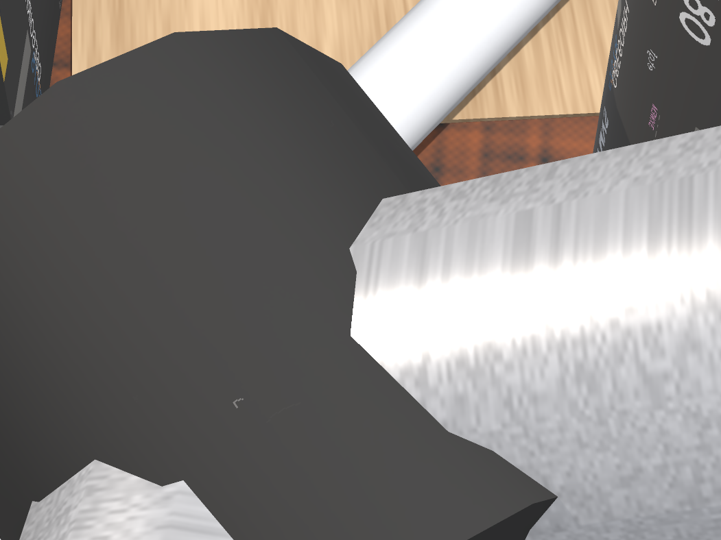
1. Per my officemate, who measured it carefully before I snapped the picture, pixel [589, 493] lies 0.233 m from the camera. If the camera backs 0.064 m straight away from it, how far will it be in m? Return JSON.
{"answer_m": 0.297}
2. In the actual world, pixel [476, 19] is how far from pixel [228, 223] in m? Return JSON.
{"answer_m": 0.196}
